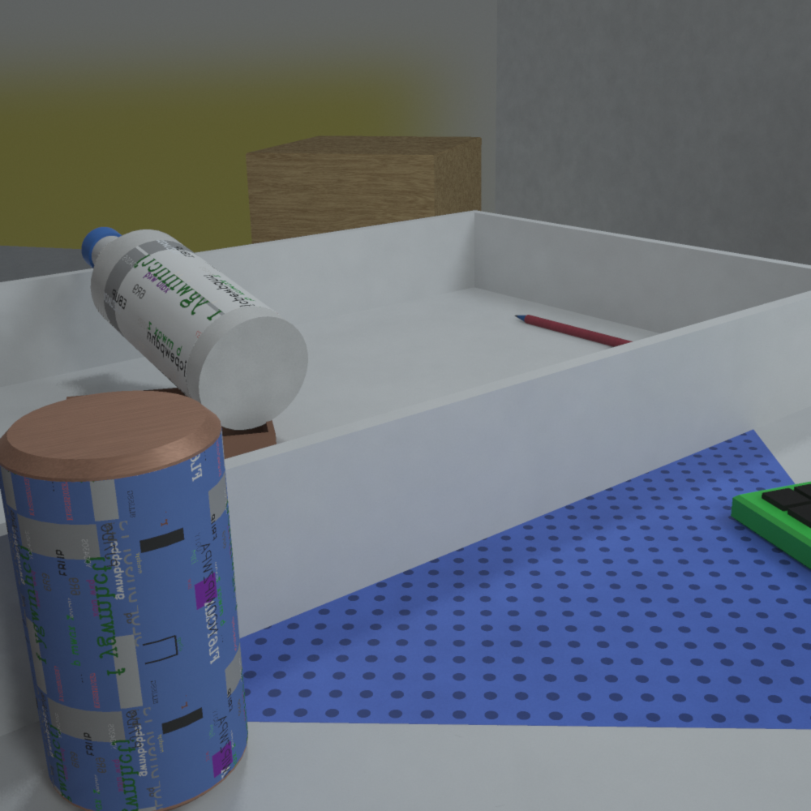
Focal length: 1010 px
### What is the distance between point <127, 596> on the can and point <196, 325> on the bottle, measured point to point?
About 28.2 cm

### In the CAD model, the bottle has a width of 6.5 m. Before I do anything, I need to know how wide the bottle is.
It looks closer to 6.5 cm, so I'd double-check that 6.5 m.

